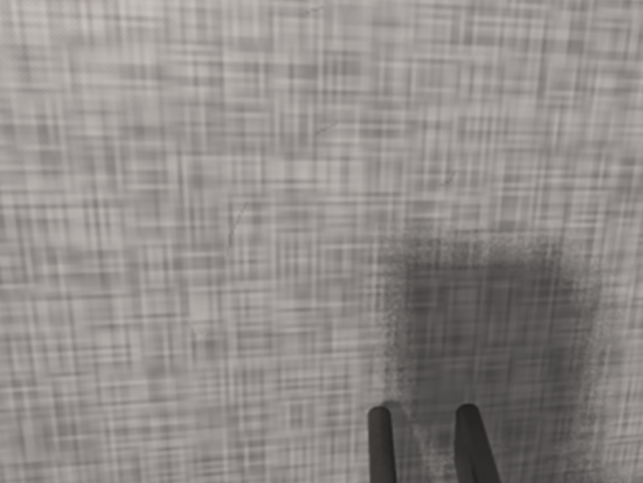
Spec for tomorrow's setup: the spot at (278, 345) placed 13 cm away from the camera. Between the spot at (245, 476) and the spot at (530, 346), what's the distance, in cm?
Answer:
About 6.1 cm
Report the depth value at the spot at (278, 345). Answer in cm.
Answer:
About 10.3 cm
